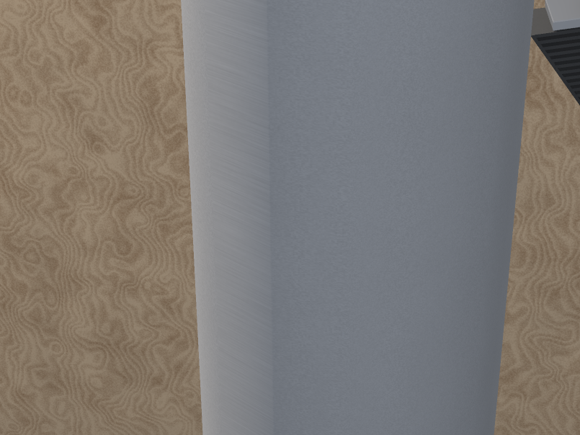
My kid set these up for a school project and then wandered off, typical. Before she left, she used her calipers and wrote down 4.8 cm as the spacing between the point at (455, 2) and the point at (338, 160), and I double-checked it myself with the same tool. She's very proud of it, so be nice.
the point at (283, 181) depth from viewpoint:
31.5 cm
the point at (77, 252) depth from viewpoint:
123.7 cm
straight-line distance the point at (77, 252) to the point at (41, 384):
18.8 cm
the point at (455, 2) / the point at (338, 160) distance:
4.8 cm
